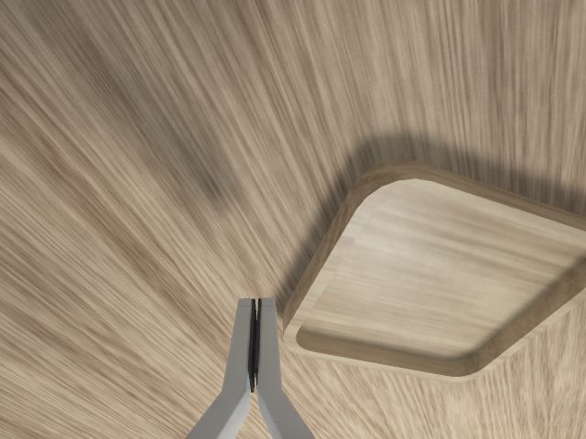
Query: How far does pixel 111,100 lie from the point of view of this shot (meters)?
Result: That's 0.109 metres.
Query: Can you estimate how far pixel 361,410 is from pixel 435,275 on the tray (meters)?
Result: Looks like 0.131 metres.
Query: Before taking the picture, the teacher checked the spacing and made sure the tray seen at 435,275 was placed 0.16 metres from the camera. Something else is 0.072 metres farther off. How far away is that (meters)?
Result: It works out to 0.232 metres.
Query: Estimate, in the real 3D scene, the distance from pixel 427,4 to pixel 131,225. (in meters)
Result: 0.122 metres
